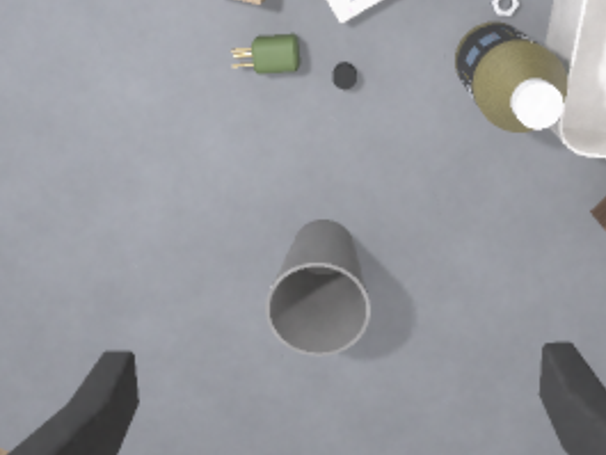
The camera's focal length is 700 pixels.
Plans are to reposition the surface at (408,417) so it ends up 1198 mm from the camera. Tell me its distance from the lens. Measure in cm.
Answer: about 72.4cm
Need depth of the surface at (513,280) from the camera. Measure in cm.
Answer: about 65.4cm
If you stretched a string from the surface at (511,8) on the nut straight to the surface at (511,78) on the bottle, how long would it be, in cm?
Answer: about 12.9cm
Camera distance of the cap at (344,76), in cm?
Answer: about 56.8cm
